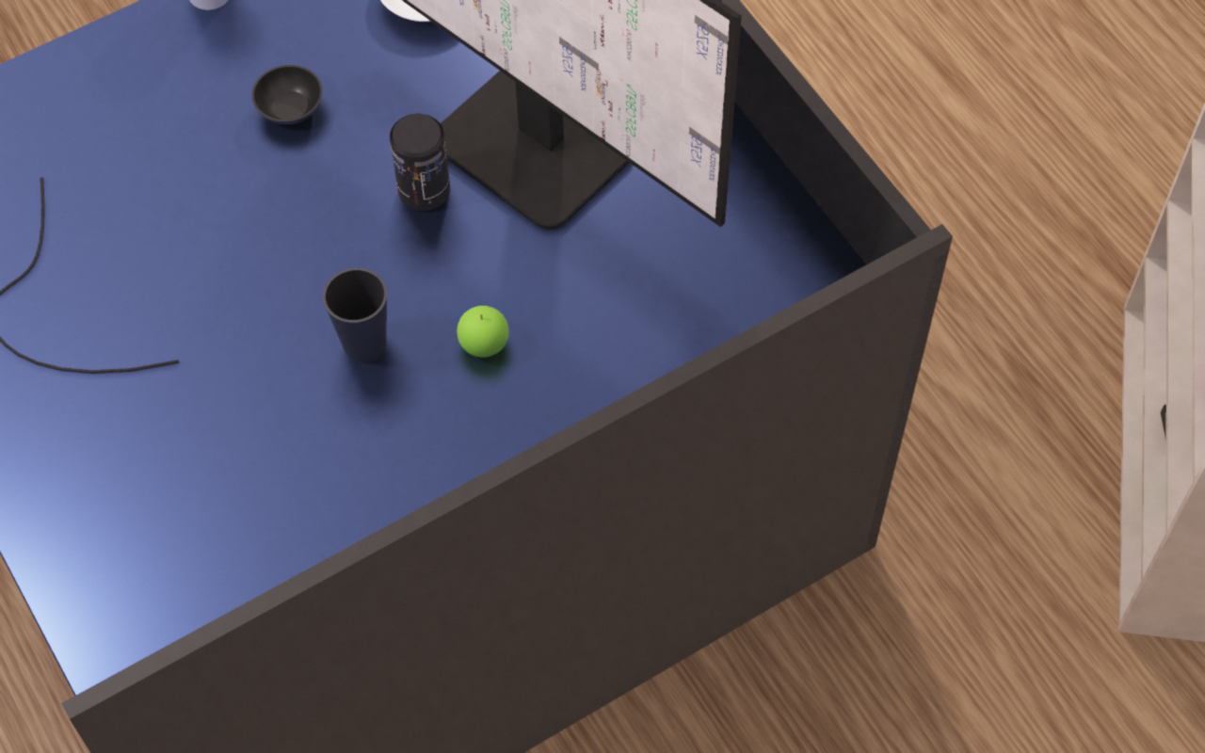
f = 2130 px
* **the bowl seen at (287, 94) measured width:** 0.09 m
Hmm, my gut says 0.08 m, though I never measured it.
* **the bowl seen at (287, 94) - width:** 0.09 m
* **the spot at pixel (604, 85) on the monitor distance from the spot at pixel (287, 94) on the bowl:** 0.51 m
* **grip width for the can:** 0.06 m
